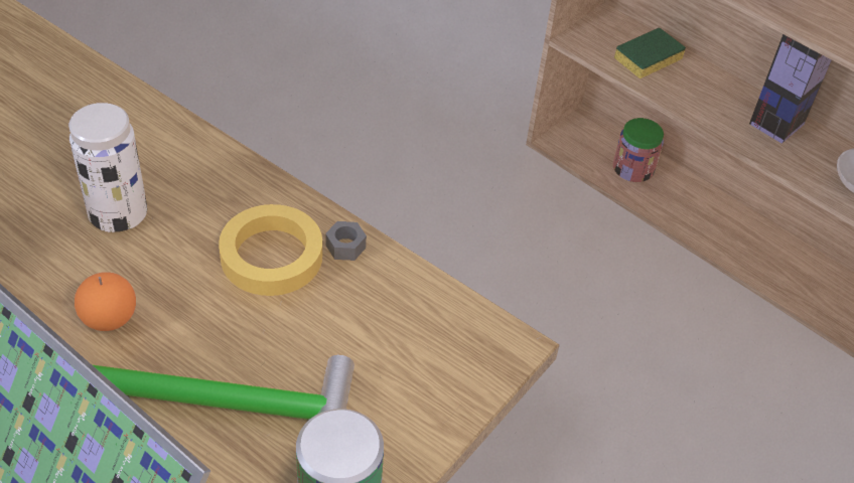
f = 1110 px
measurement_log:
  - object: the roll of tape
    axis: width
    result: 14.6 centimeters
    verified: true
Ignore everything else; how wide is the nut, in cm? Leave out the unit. 5.9
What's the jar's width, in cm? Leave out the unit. 8.6
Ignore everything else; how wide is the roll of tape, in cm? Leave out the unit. 14.6
